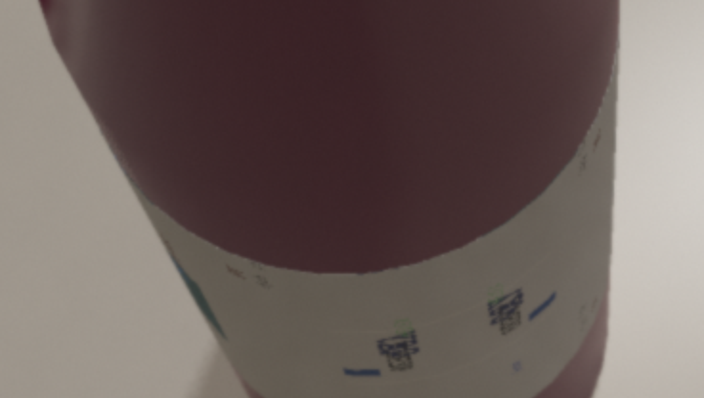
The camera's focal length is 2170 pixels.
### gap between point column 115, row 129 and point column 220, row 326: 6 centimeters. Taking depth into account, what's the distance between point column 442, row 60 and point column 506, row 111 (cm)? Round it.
I get 1 centimeter.

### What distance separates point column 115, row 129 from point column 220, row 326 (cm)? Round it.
6 centimeters, going by the figure you gave.

